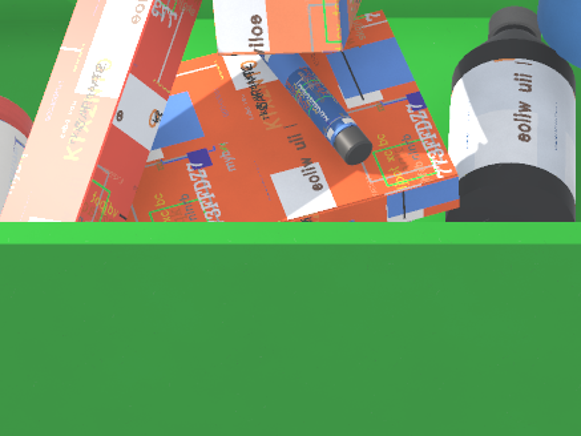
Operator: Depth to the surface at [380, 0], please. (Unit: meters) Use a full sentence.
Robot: Along the camera's viewing axis, the surface at [380, 0] is 1.57 m out.
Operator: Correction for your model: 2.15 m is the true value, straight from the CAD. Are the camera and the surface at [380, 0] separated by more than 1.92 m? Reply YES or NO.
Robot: YES
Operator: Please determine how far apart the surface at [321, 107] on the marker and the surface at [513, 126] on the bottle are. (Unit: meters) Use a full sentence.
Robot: A straight line from the surface at [321, 107] on the marker to the surface at [513, 126] on the bottle would be 0.21 m long.
